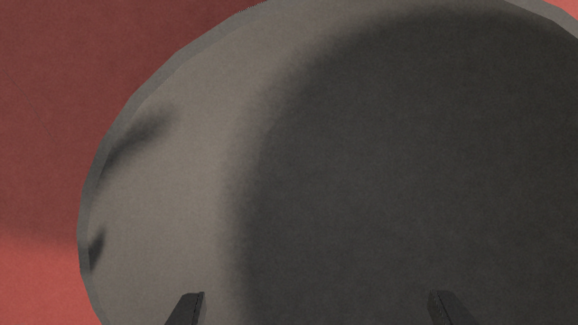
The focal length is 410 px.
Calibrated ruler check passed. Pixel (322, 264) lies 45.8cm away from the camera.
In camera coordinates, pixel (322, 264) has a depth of 45.8cm.
